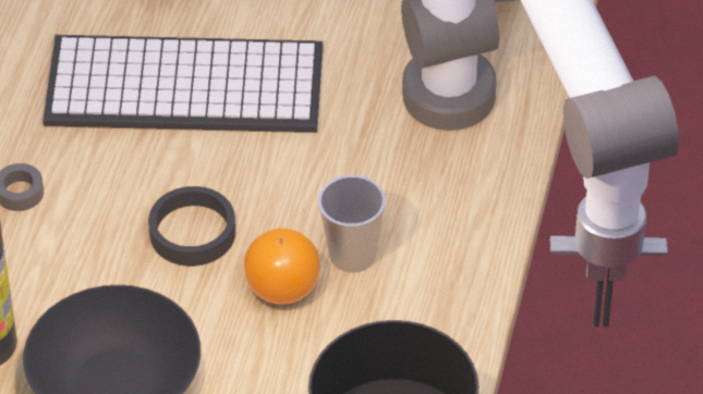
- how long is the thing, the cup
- I make the cup about 0.1 m.
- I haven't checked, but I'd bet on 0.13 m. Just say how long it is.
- I'd put the cup at 0.1 m.
